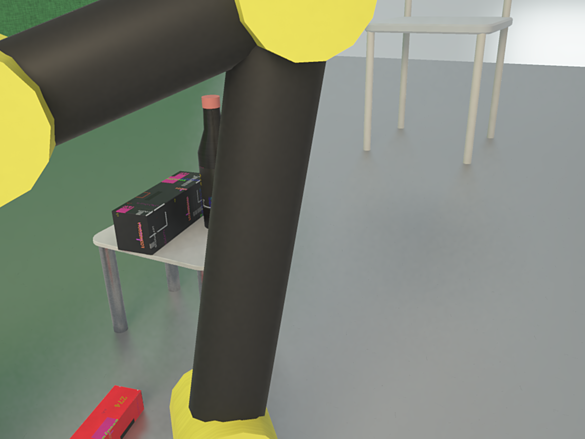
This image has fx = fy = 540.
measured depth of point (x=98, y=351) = 95.4 centimetres
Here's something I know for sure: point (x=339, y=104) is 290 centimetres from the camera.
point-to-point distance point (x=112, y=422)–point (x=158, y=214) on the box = 32.5 centimetres
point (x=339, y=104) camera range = 290 centimetres
